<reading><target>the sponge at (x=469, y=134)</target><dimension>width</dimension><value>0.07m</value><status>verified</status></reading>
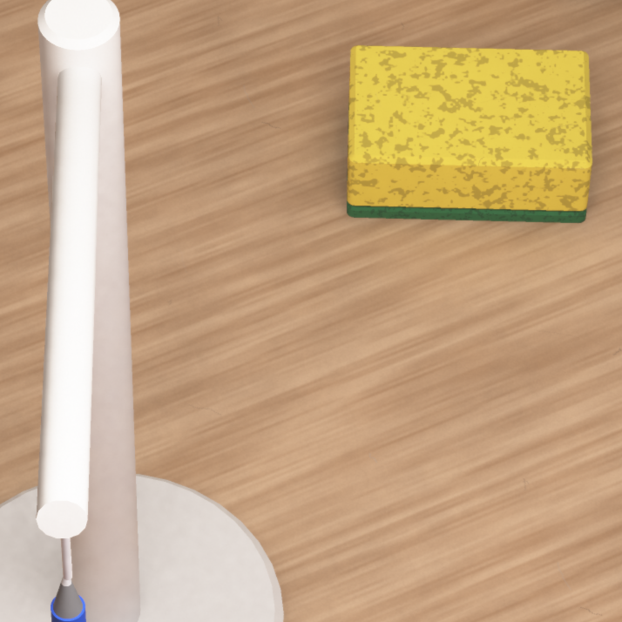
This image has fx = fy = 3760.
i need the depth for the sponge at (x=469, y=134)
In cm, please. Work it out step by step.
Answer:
True size = 7.0 cm (from the question)
Opposite edges: (348, 131), (591, 137)
Apparent size = sqrt((591 - 348)^2 + (137 - 131)^2) = 243 px
Distance from the camera = focal length * true size / apparent size = 3760 * 7.0 / 243 = 108.3 cm
